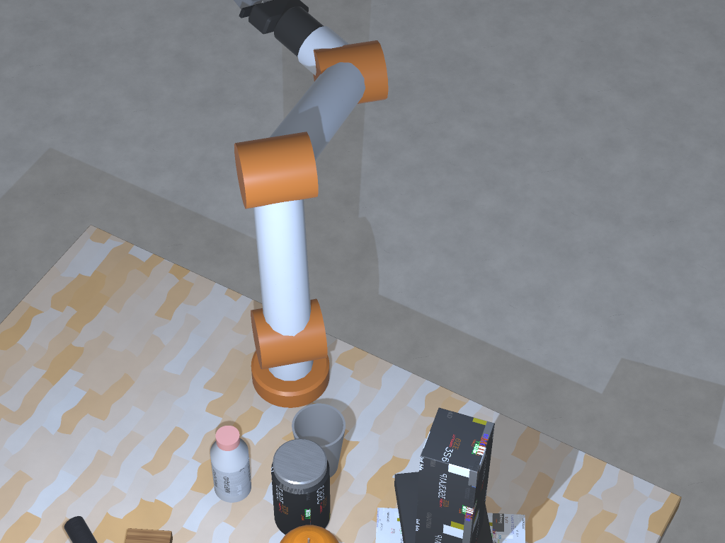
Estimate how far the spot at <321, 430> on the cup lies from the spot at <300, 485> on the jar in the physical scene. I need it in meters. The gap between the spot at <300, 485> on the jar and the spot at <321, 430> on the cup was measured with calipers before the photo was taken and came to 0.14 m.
0.14 m.
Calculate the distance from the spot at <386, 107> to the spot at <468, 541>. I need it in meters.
Approximately 1.43 m.
